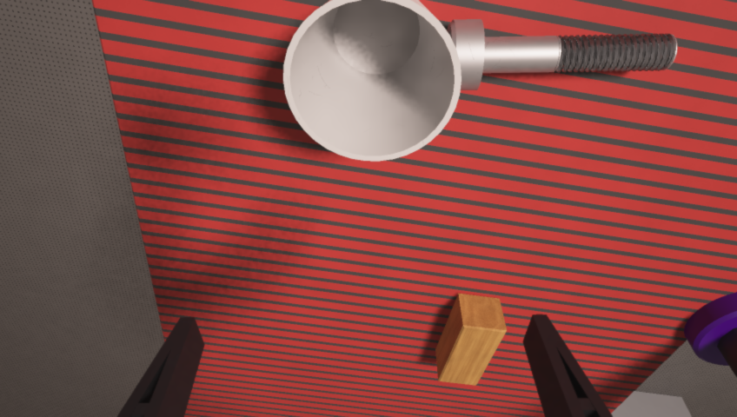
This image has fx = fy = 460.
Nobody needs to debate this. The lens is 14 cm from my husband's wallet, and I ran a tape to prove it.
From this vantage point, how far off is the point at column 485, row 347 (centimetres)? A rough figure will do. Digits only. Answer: 40
